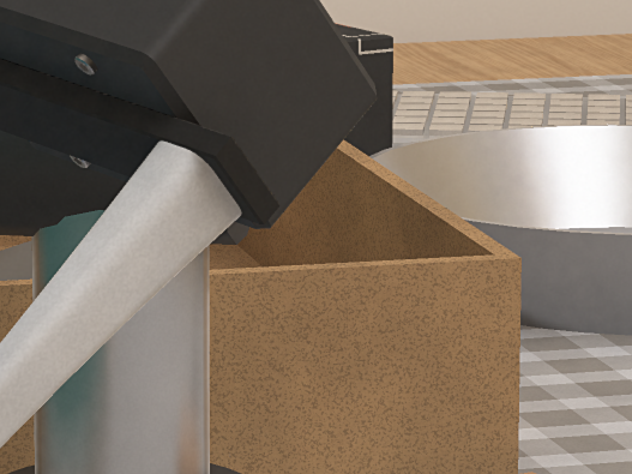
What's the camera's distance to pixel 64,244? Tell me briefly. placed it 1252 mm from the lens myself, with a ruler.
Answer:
1252 mm from the camera.
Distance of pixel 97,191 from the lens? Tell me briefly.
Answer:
1237 mm.
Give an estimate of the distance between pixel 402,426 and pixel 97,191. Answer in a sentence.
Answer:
I get 261 mm.
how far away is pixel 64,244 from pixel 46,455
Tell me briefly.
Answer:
79 mm
